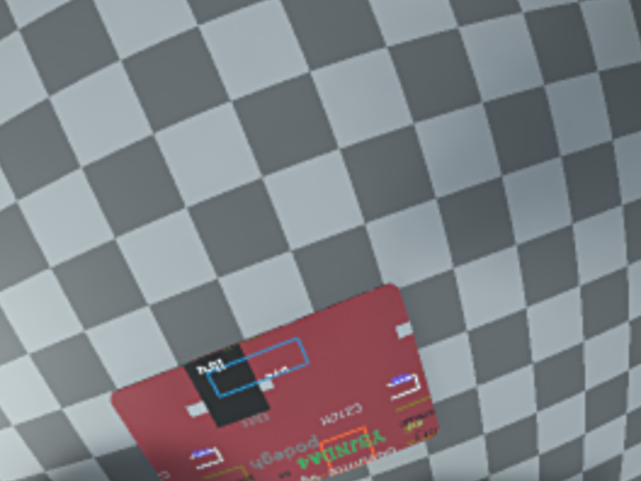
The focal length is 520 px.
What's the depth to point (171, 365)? 13.2 cm, roughly.
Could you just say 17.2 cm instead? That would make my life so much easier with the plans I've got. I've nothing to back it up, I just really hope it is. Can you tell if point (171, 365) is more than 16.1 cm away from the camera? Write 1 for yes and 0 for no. 0
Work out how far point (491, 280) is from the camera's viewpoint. It's roughly 13.8 cm from the lens.
